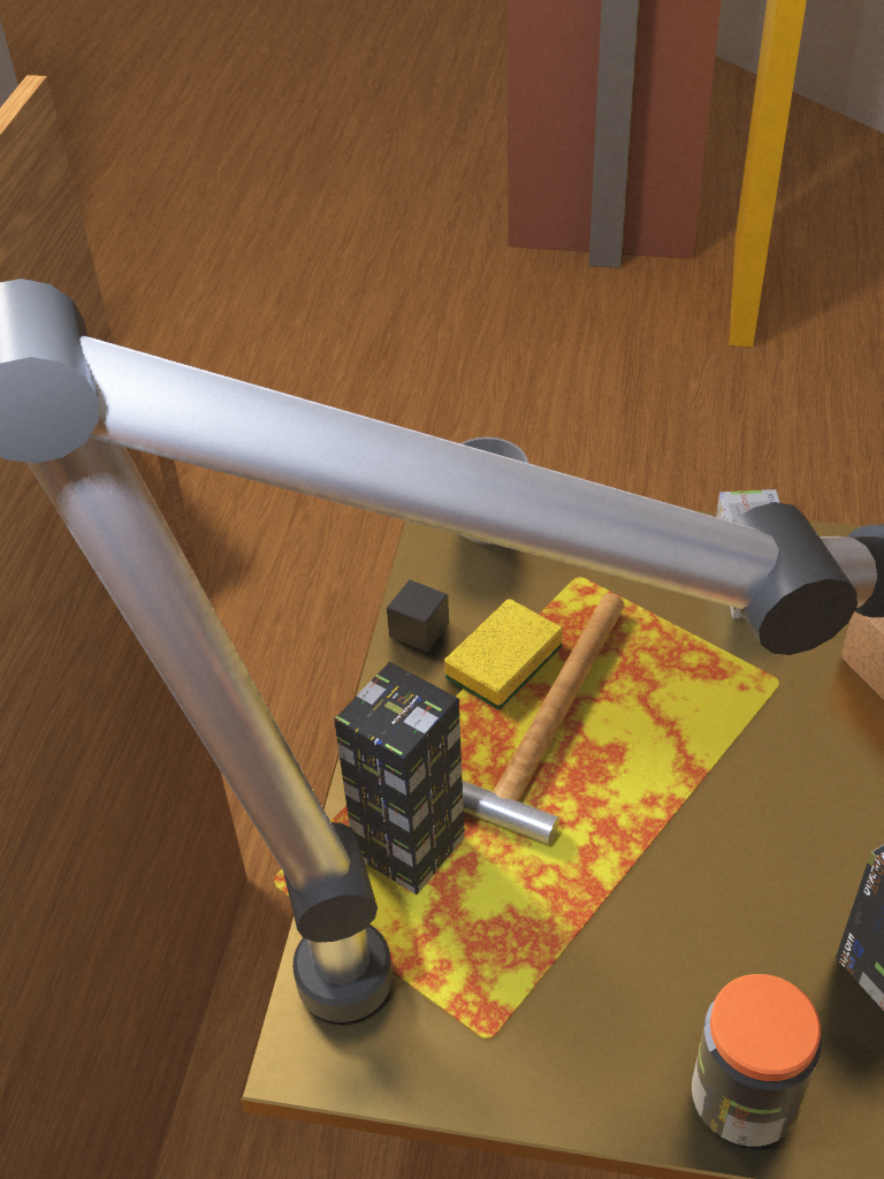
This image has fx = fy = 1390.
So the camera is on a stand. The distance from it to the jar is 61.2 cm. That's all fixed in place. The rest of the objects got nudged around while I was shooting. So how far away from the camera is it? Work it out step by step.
Distance = 61.2 cm (given)
So the depth is 61.2 cm.
